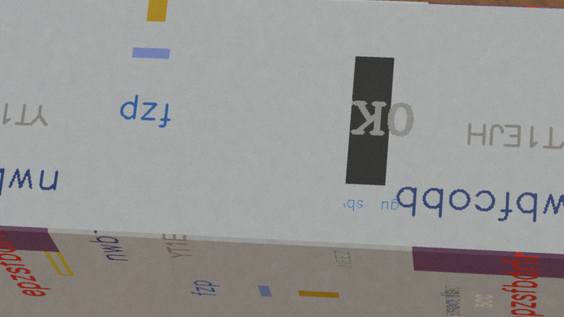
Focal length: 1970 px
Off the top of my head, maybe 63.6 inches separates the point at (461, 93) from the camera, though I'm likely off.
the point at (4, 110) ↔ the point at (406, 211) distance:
3.6 inches.
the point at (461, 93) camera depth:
16.8 inches.
